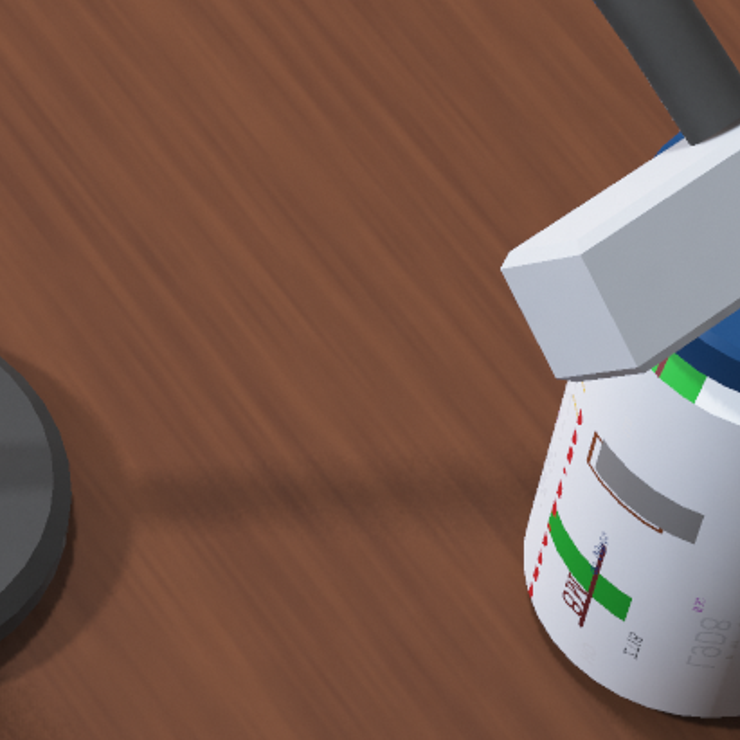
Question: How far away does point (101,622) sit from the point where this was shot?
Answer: 112.8cm

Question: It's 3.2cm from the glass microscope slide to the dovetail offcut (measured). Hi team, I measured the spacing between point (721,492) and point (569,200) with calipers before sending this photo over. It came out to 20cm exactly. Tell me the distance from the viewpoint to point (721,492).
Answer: 105.9cm

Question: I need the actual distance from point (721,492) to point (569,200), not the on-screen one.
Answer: 20cm

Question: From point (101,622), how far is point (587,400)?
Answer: 14.8cm

